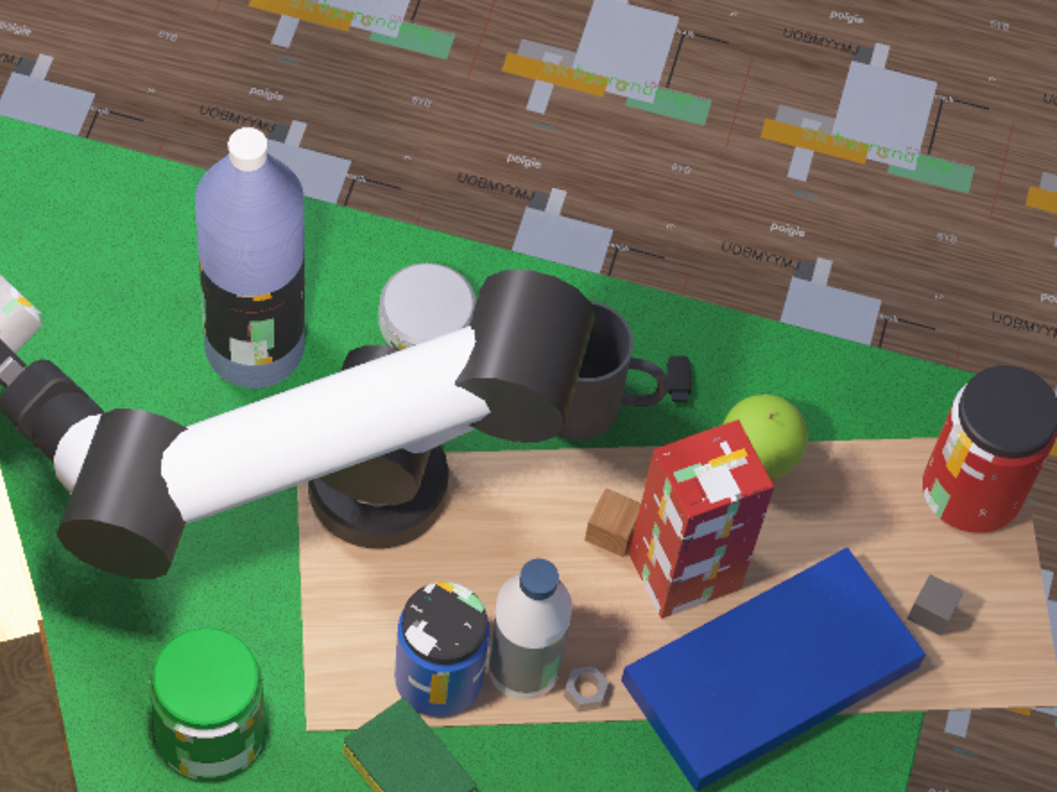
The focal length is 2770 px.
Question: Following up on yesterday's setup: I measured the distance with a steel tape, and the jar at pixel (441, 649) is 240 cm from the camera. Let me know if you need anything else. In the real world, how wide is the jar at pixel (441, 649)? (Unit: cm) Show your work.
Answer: Depth ≈ 240.0 cm, as given
Endpoints: (396, 646), (485, 652)
Size in pixels = √((485 - 396)² + (652 - 646)²) = 89 px
Actual size = depth × size in pixels / focal length = 240.0 × 89 / 2770 = 7.7 cm
